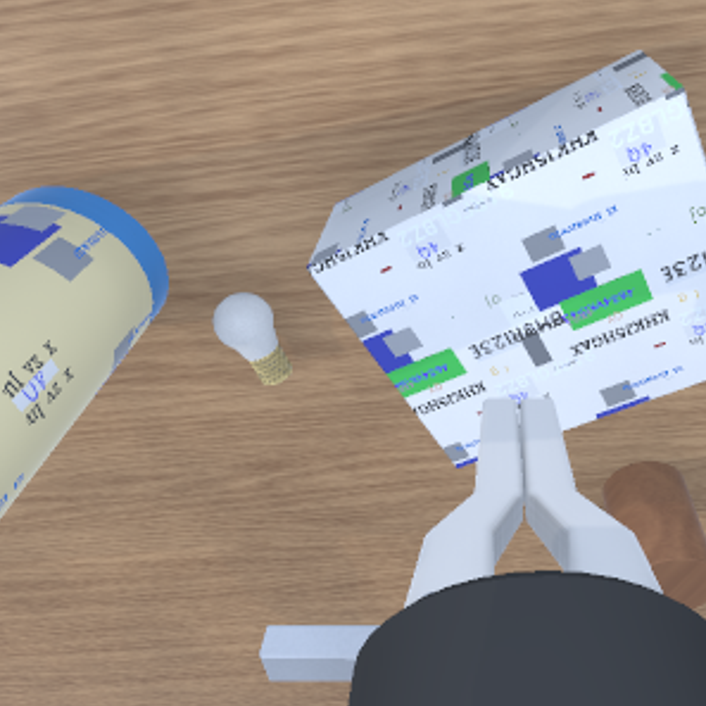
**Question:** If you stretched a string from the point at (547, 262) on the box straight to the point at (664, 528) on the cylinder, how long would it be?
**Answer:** 0.15 m

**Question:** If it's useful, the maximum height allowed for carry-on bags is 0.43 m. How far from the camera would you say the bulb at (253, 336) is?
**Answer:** 0.24 m

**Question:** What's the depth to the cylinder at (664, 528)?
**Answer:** 0.25 m

